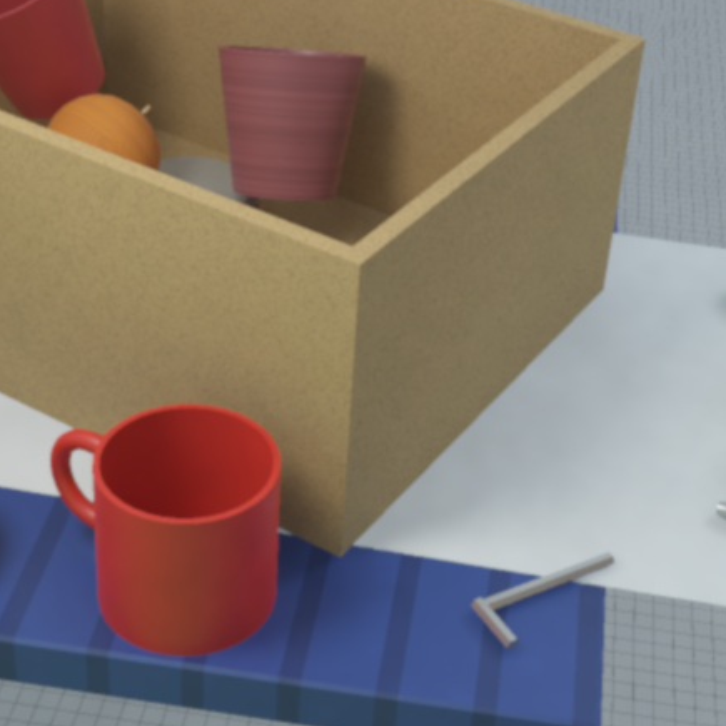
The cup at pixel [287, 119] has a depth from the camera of 37 inches.
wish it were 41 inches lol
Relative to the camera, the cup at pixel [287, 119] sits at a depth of 37 inches.
